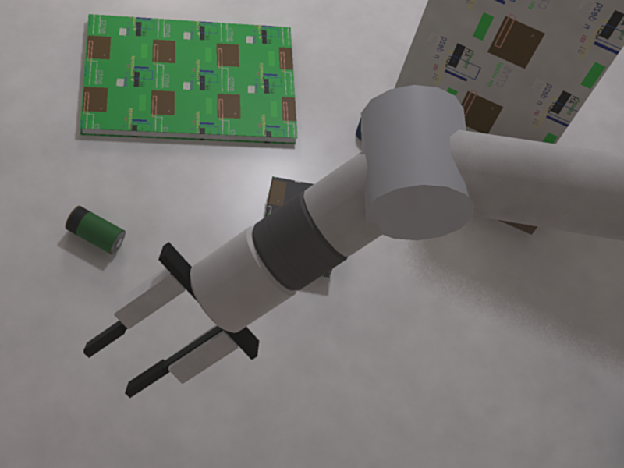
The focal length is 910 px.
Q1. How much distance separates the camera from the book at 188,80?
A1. 96 cm

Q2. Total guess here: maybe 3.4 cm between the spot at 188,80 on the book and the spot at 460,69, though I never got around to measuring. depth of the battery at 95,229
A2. 84.4 cm

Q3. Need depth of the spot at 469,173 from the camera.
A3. 54.7 cm

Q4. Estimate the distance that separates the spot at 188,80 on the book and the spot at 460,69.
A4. 28.4 cm

